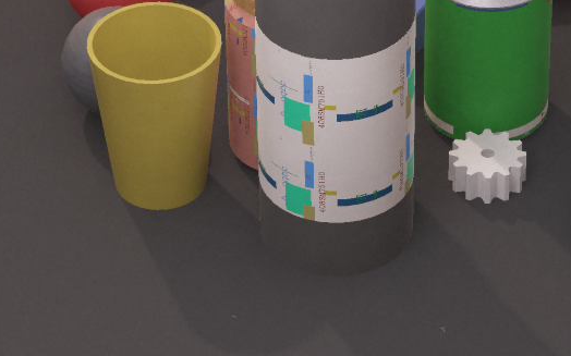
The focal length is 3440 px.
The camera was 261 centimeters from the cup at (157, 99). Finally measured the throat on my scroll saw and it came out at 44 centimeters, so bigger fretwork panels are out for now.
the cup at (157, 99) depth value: 261 centimeters
